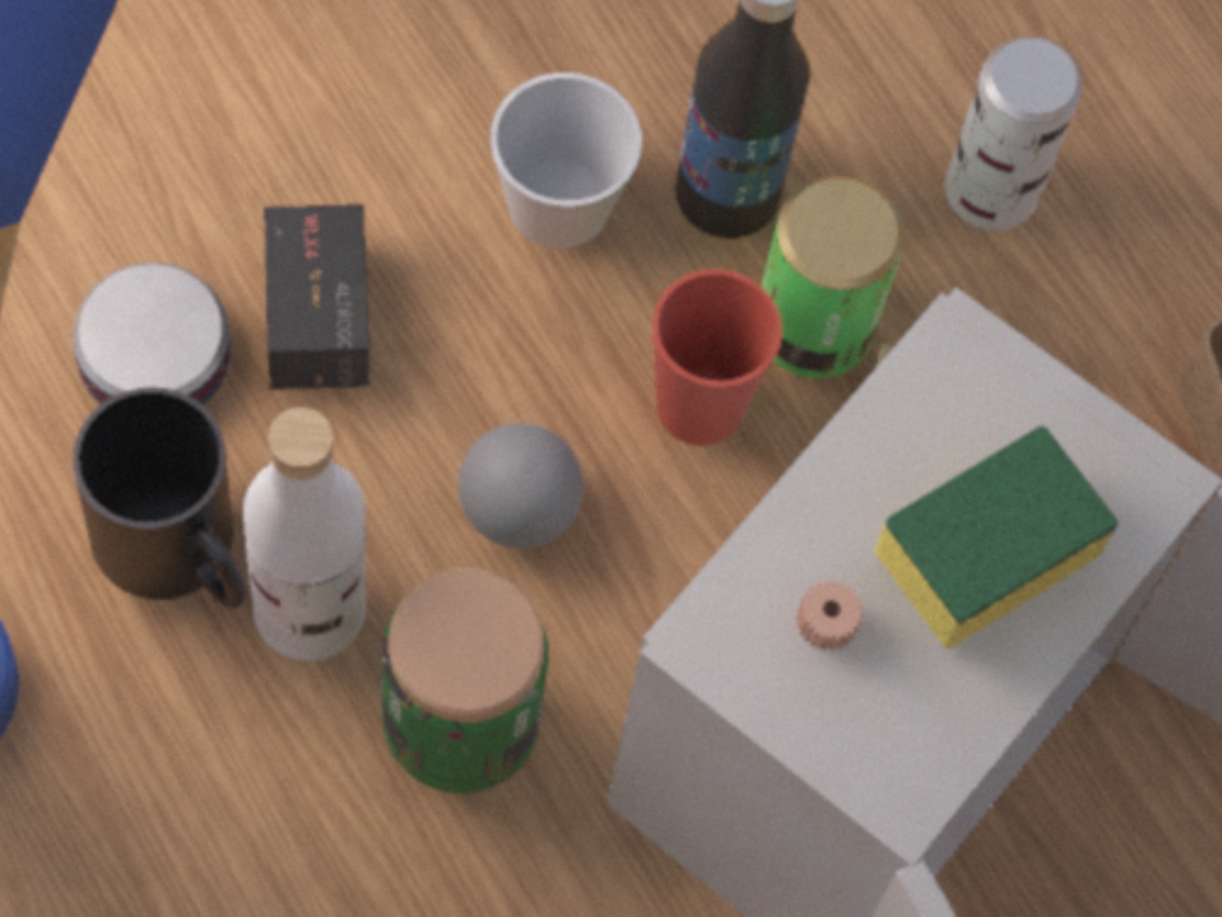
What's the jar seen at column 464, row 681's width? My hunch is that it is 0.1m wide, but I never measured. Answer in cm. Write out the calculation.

Depth: about 159.4 cm
Endpoints: (384, 681), (545, 681)
Size in pixels = 545 - 384 = 161 px
Focal length: about 3260 px
Real size = depth * size in pixels / focal length = 159.4 * 161 / 3260 = 7.9 cm
